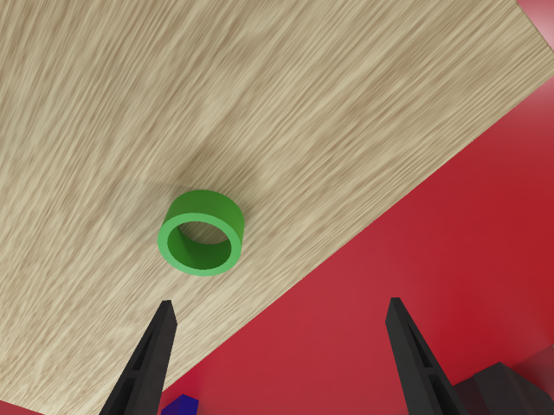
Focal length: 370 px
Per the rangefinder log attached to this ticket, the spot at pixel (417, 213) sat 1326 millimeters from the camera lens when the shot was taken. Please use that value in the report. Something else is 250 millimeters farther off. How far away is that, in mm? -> 1576 millimeters
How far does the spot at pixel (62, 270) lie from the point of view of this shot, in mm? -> approx. 531 millimeters
